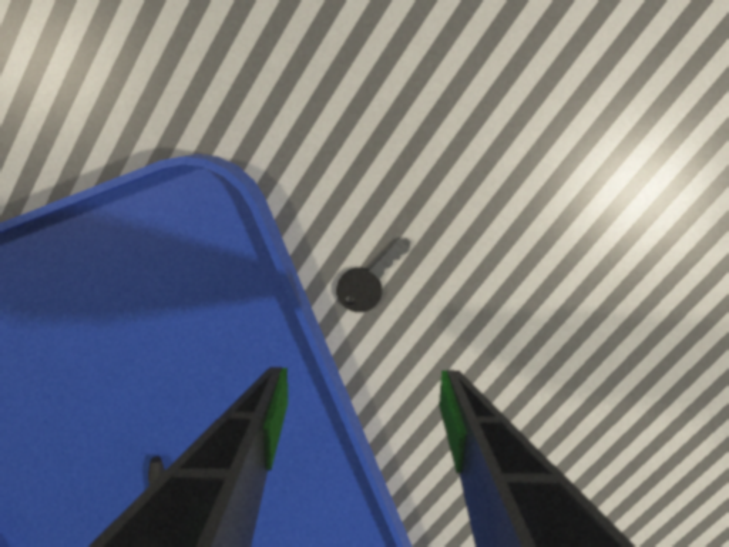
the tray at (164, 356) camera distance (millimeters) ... 205
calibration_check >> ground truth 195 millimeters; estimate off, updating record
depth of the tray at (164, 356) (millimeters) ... 195
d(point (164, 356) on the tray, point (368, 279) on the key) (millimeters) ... 89
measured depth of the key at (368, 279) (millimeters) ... 183
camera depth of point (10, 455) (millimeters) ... 211
